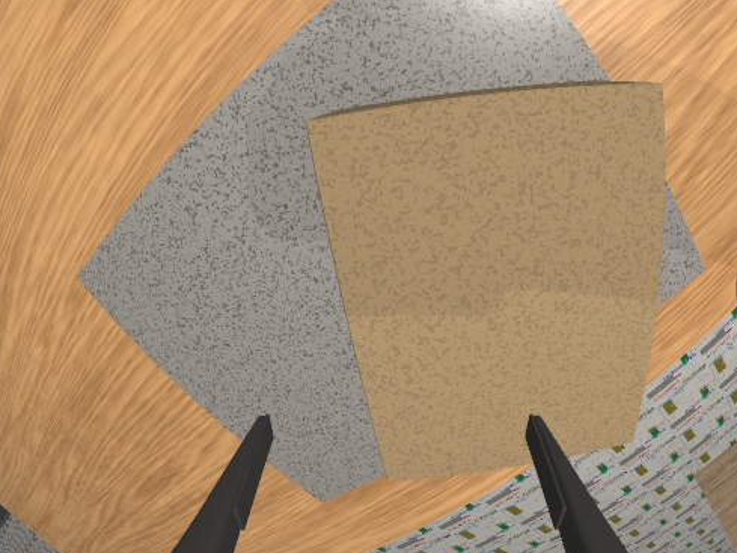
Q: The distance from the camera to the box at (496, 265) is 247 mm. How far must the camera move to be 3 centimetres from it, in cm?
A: 21.7 centimetres
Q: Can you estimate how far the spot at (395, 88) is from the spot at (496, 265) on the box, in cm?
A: around 15.6 centimetres
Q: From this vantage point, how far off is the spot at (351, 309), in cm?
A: around 26.6 centimetres
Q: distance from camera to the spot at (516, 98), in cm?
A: around 20.8 centimetres
